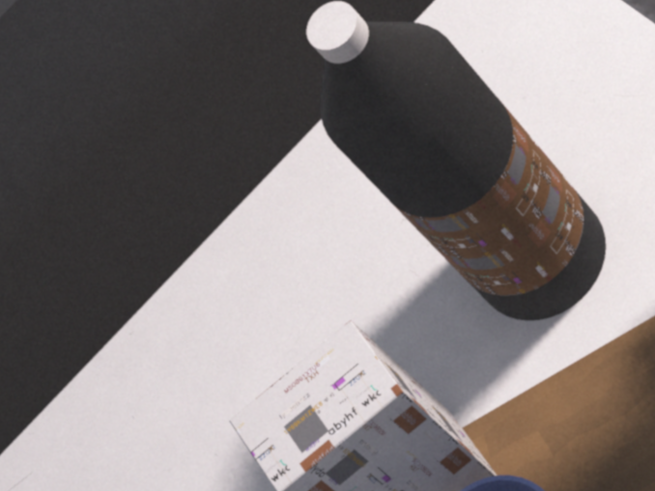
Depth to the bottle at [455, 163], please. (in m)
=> Approx. 1.7 meters.
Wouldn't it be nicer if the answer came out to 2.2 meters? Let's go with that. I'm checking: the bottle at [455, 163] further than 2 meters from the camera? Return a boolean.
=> False
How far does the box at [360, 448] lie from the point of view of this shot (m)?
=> Approx. 1.7 meters.
